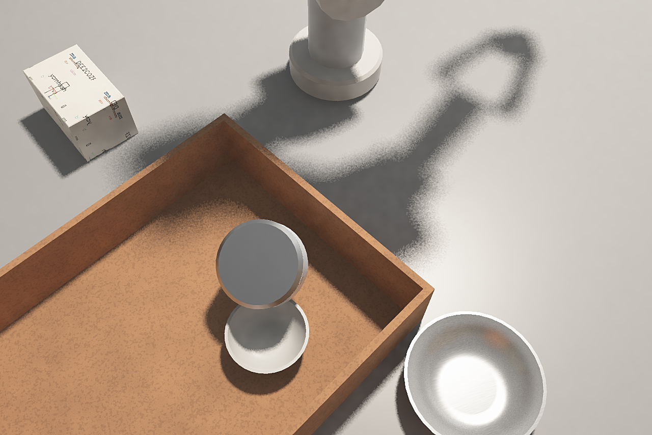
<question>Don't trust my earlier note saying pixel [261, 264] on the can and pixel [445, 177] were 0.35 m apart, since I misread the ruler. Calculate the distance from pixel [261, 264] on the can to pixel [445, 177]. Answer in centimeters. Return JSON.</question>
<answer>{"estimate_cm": 27}</answer>
